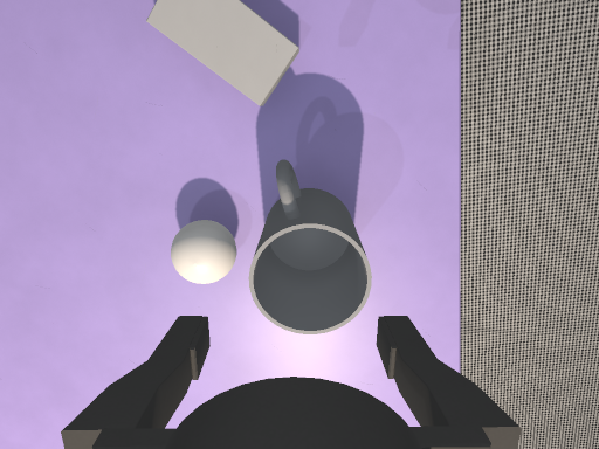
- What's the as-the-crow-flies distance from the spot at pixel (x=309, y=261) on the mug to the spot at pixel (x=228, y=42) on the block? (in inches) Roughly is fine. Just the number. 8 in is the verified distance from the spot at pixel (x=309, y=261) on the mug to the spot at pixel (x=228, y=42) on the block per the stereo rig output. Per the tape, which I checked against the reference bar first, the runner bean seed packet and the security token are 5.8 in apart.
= 8
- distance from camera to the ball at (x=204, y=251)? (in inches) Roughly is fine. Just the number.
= 12
